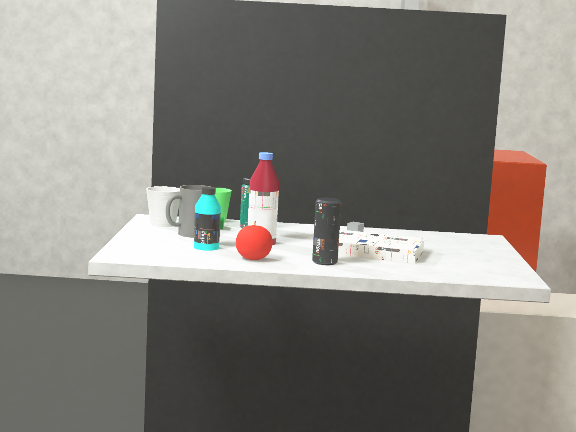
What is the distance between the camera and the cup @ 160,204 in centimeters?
239 cm, roughly.
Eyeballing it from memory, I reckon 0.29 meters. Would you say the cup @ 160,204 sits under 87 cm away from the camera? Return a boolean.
False
